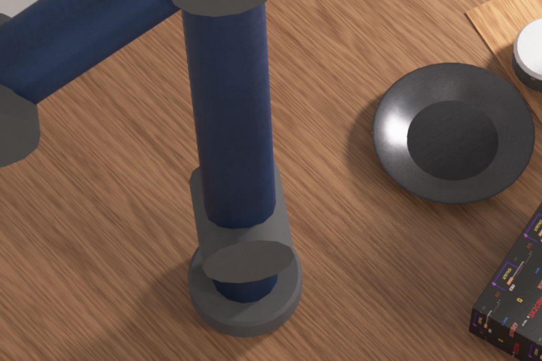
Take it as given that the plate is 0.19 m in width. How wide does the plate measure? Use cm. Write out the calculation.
Actual size ≈ 19.0 cm (your figure)
No estimate is needed, so the answer is 19.0 cm.
